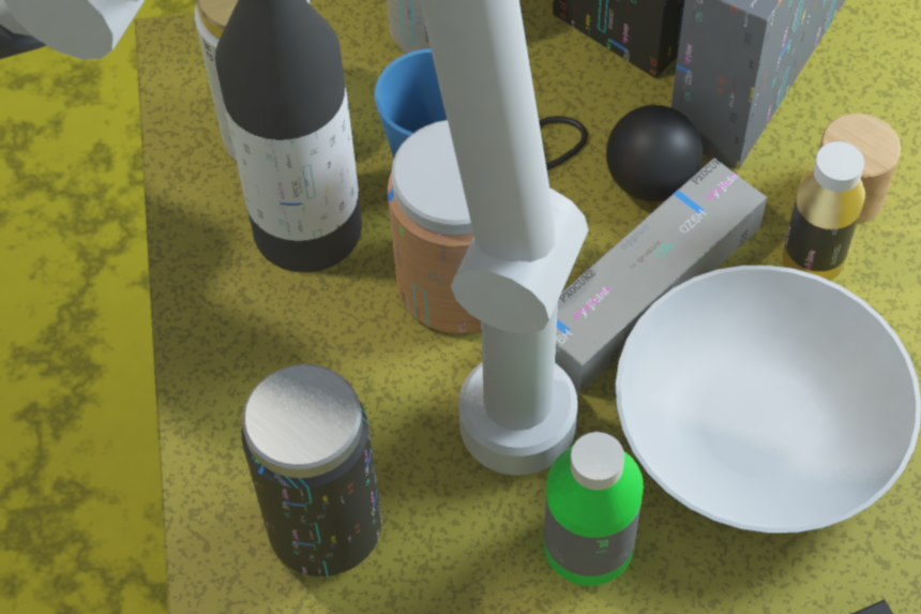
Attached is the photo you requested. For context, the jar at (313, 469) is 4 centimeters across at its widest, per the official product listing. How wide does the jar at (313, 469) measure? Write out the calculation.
Actual size ≈ 4.0 cm (given)
Answer: 4.0 cm
